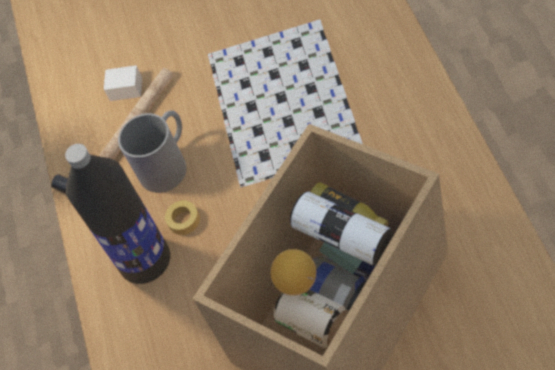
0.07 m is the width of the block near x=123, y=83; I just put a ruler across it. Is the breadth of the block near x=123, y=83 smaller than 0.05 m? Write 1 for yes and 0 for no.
0
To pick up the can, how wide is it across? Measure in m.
0.06 m
